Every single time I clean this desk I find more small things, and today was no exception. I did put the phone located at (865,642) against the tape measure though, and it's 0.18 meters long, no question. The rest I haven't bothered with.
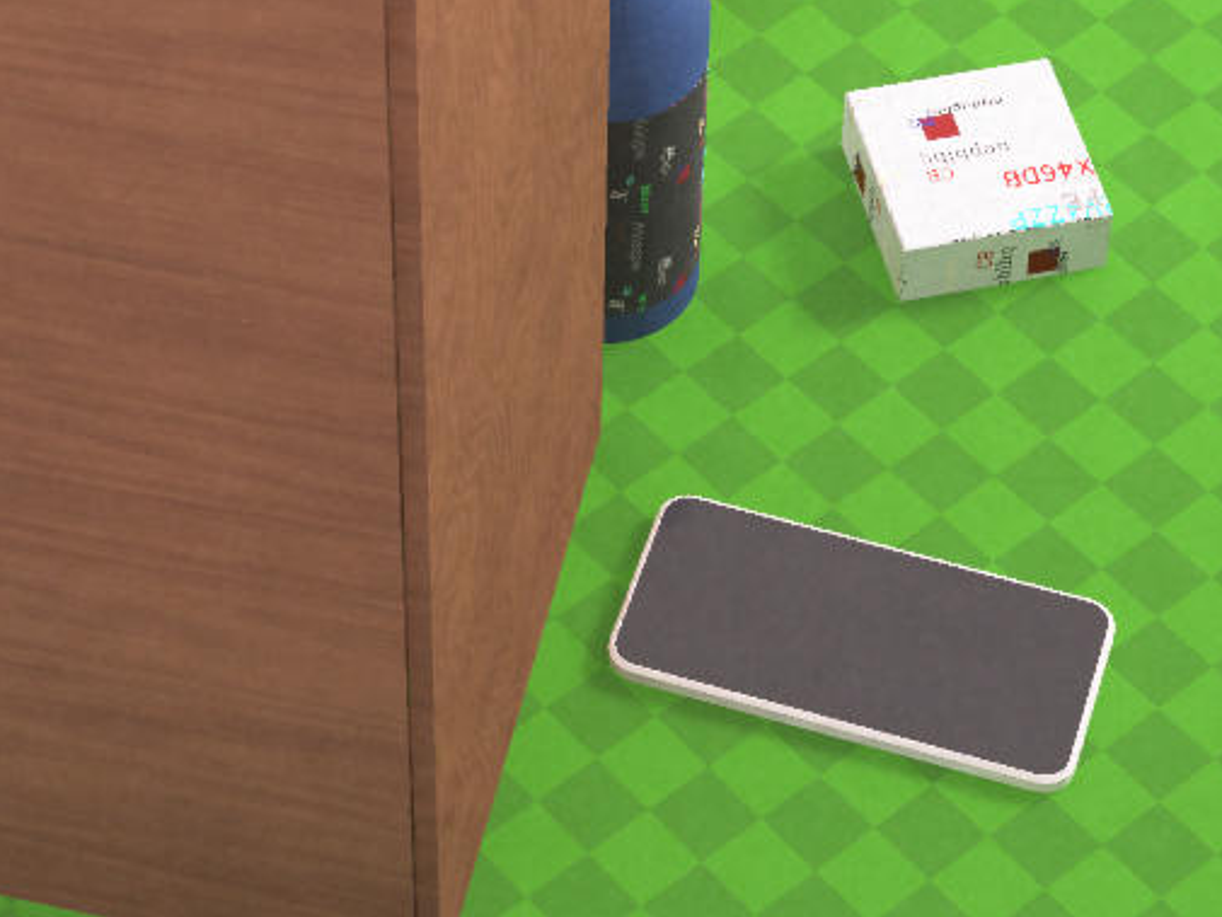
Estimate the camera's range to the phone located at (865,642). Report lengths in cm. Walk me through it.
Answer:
Actual size = 18.0 cm (as stated)
Edge pixels: (634, 578), (1092, 703)
Size in pixels = sqrt((1092 - 634)^2 + (703 - 578)^2) = 475 px
Focal length ≈ 4460 px
Distance from the camera = focal length * actual size / size in pixels = 4460 * 18.0 / 475 = 169.0 cm
